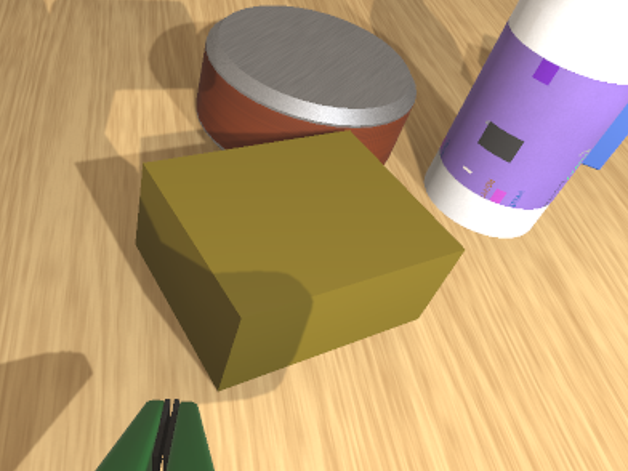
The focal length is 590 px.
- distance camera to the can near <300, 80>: 22 cm
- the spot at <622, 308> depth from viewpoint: 23.5 cm
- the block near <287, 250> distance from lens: 15.7 cm
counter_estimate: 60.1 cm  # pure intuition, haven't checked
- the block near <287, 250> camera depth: 15.7 cm
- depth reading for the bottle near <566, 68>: 20.2 cm
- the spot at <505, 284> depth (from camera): 22.6 cm
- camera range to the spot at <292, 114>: 21 cm
